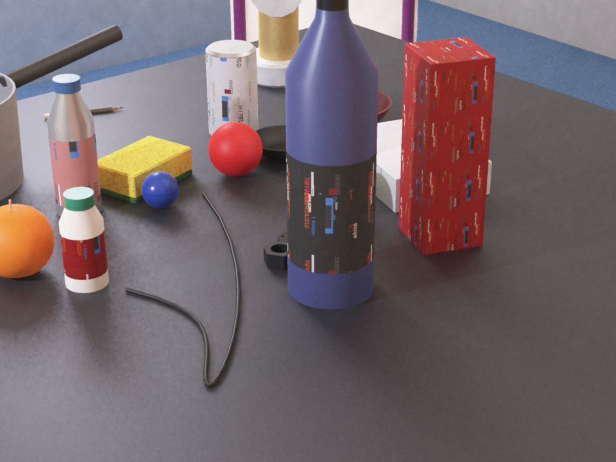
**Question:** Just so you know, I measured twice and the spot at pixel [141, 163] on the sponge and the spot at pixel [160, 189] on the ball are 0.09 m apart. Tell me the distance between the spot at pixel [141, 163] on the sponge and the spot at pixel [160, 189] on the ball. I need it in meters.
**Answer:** 0.09

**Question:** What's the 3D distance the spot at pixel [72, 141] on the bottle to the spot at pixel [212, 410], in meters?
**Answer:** 0.56

